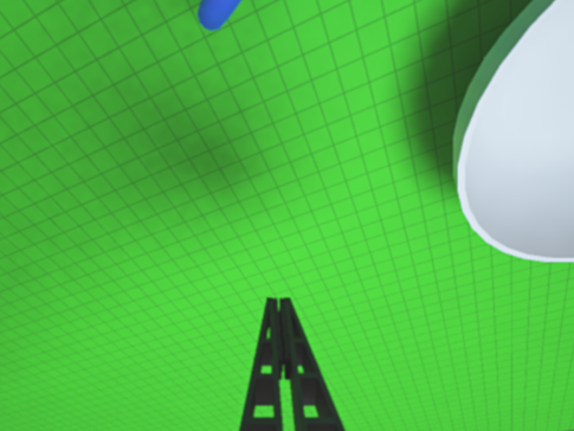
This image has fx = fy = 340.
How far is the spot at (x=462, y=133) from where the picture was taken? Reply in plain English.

It's about 6 inches away.

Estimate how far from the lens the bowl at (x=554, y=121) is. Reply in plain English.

Somewhere near 8.1 inches.

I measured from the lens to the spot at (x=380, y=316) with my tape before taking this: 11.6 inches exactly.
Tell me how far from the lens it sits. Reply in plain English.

According to the information above, 11.6 inches.

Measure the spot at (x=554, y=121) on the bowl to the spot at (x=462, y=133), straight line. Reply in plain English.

3.5 inches

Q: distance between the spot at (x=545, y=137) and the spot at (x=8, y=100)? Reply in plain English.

11.3 inches

